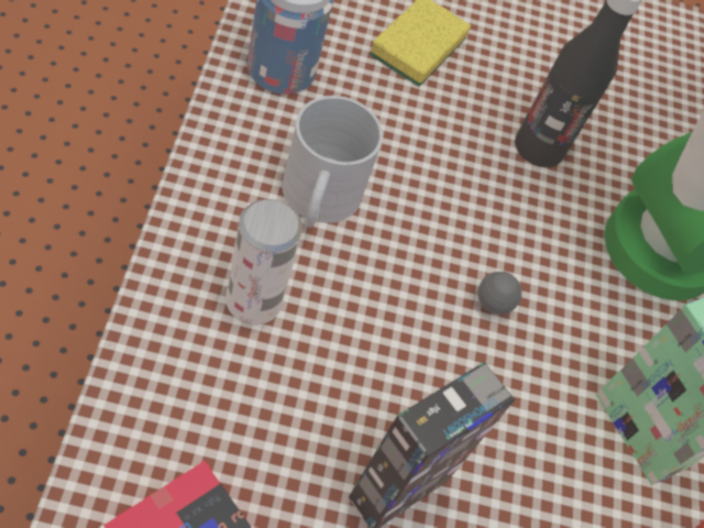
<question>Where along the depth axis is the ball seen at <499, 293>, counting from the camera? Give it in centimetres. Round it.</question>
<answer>91</answer>
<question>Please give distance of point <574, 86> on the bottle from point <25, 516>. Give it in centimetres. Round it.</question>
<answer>101</answer>
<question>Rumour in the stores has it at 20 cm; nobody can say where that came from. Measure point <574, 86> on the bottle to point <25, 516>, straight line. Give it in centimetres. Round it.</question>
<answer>101</answer>
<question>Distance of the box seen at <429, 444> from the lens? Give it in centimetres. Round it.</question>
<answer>66</answer>
